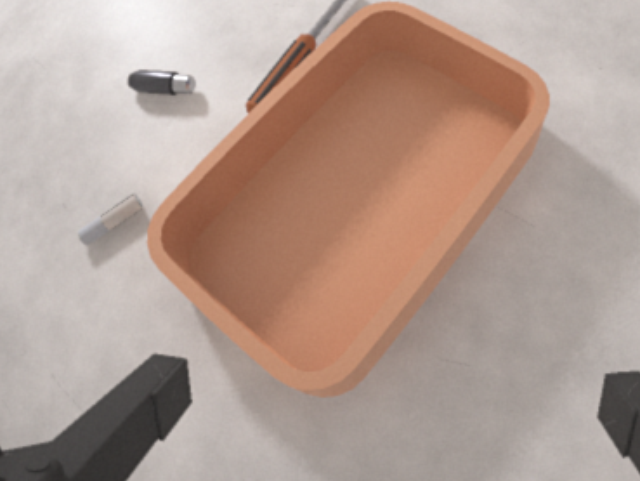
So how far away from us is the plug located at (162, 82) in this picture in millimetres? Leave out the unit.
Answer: 331
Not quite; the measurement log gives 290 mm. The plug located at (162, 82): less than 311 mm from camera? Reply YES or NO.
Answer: YES
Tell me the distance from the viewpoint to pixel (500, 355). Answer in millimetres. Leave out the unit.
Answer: 218
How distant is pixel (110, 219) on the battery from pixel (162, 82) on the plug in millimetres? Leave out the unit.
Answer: 85
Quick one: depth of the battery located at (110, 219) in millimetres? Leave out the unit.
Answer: 267
